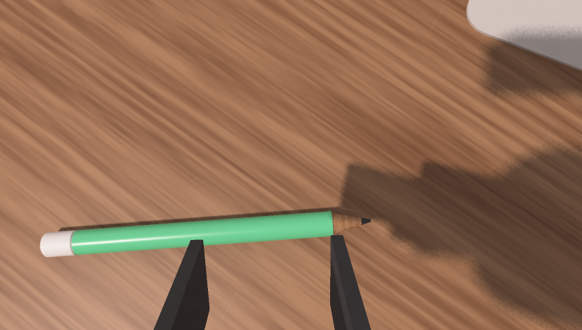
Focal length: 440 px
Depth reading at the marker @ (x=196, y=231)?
Approx. 19.3 cm.

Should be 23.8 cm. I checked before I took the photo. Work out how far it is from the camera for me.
23.8 cm.

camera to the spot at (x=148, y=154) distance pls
Approx. 26 cm.

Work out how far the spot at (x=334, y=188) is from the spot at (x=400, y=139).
Approx. 4.9 cm.

